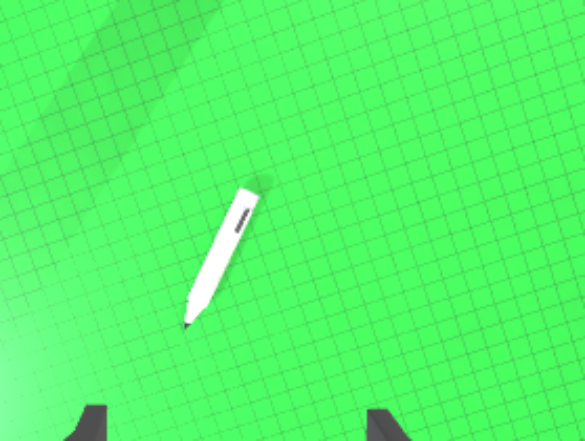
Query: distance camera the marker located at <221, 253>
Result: 42.8 centimetres
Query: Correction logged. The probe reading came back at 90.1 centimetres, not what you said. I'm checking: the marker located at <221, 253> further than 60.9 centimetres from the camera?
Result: yes
